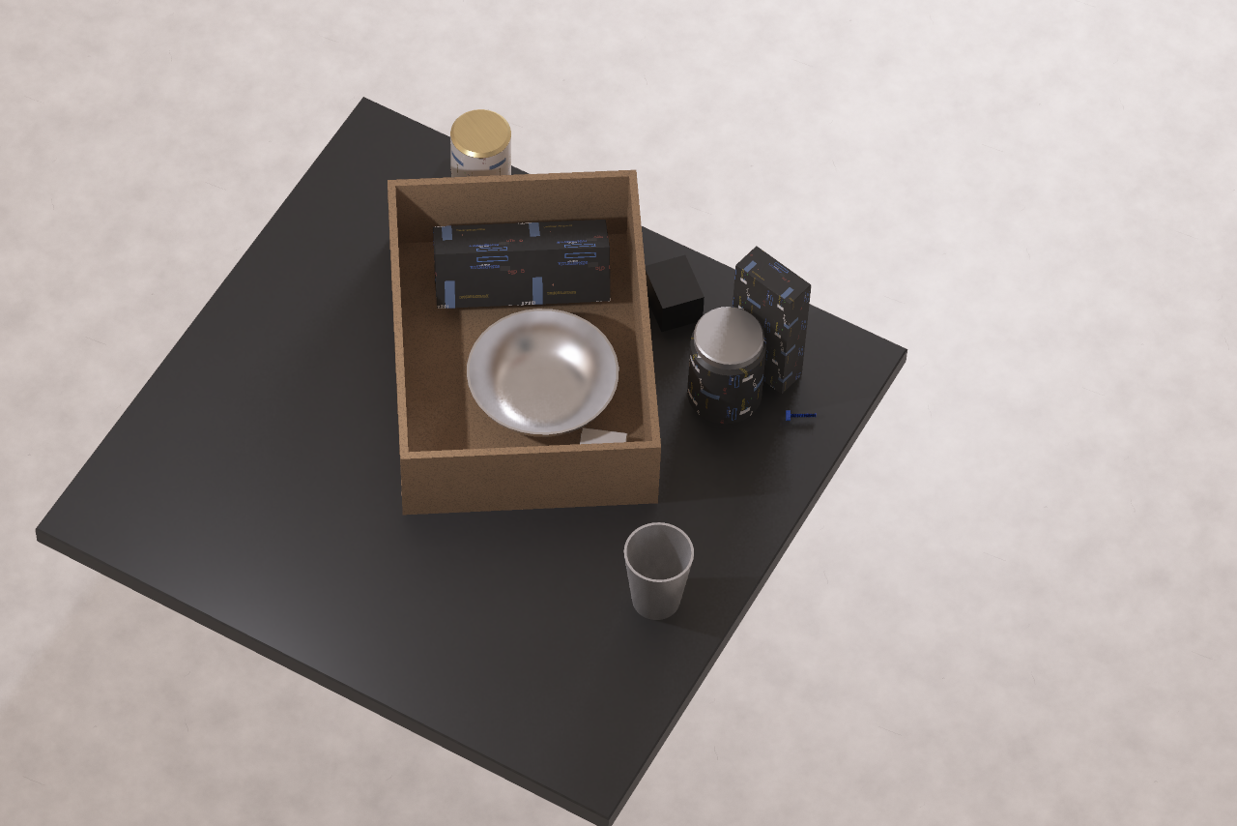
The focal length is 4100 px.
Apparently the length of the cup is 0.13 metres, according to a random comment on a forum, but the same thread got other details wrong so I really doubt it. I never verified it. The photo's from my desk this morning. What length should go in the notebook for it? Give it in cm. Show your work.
Distance from the camera ≈ 470.6 cm
Opposite edges: (659, 522), (659, 619)
Apparent span = 619 - 522 = 97 px
Actual span = distance from the camera * apparent span / focal length = 470.6 * 97 / 4100 = 11.1 cm
